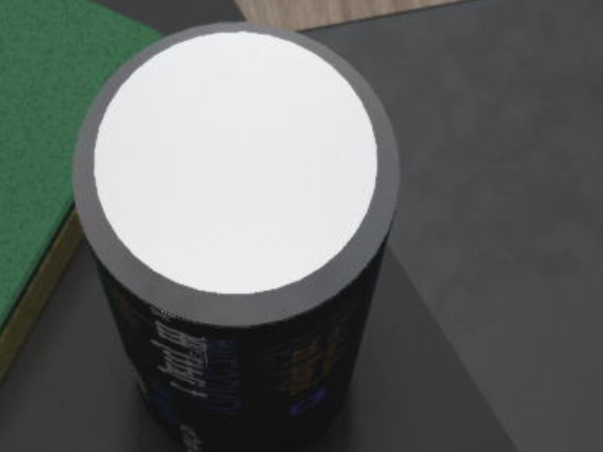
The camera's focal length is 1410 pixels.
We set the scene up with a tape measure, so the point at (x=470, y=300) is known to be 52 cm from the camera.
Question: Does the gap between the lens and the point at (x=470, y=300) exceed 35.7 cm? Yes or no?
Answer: Yes

